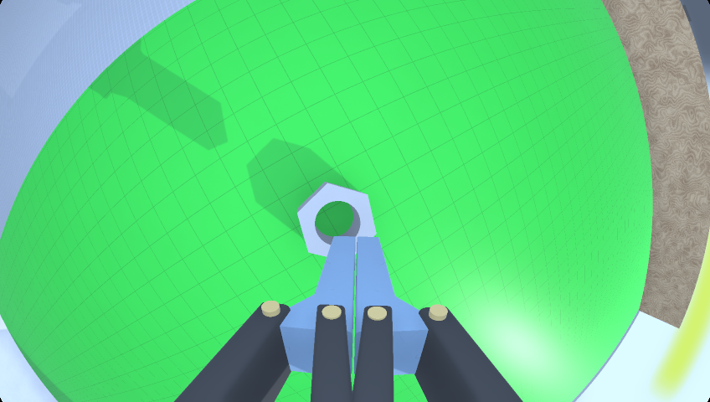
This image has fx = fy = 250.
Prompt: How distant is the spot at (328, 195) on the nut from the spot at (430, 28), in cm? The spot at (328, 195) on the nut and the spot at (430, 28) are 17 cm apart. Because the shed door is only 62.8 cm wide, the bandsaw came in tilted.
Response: 17 cm

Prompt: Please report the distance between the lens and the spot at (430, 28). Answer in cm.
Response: About 17.7 cm

